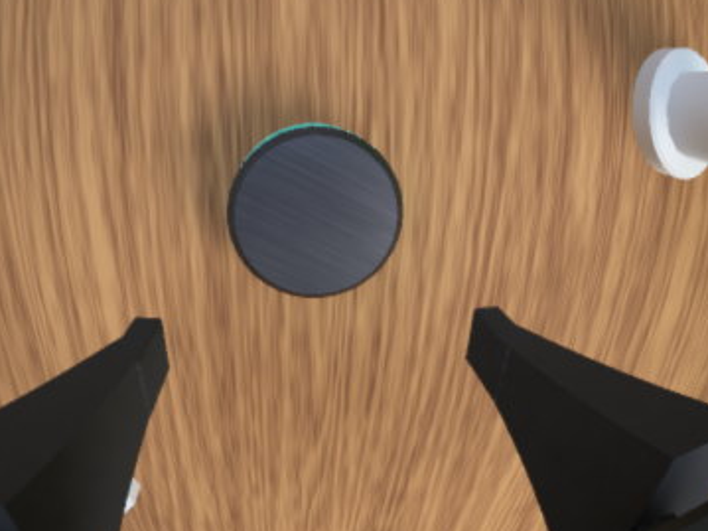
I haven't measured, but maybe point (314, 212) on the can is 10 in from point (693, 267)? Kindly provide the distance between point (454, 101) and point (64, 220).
9.2 in

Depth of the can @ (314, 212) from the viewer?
8 in

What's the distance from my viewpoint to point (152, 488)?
11.8 in

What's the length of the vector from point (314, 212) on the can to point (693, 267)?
12.9 in

